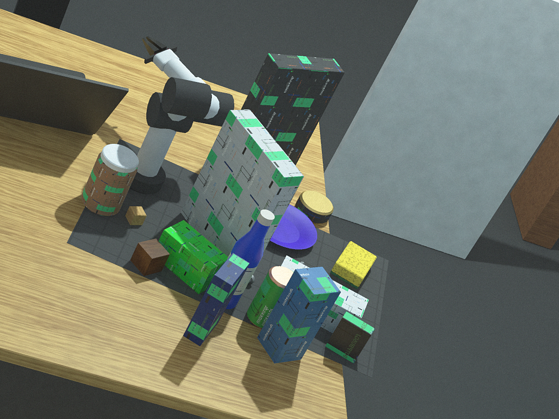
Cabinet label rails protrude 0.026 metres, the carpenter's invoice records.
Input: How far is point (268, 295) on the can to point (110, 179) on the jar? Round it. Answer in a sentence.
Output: The distance is about 0.4 metres.
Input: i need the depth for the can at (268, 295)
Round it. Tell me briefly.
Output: 2.7 metres, roughly.
